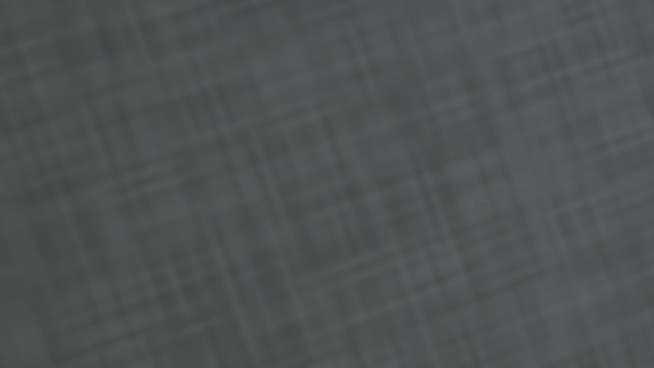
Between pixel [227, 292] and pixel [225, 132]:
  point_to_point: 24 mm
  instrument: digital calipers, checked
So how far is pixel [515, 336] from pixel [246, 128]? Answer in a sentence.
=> A string stretched from pixel [515, 336] to pixel [246, 128] would measure 53 mm.
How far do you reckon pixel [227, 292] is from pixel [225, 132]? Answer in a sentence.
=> From pixel [227, 292] to pixel [225, 132] it is 24 mm.
